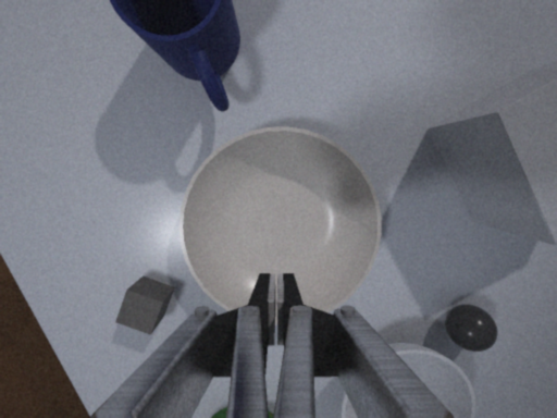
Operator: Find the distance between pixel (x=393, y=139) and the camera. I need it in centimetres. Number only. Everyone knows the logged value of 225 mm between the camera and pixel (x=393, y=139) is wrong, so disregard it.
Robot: 26.2
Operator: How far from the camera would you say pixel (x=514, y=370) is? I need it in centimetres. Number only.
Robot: 29.7
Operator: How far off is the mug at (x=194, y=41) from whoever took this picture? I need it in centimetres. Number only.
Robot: 17.9
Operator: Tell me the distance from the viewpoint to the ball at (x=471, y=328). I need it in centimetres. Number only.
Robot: 25.1
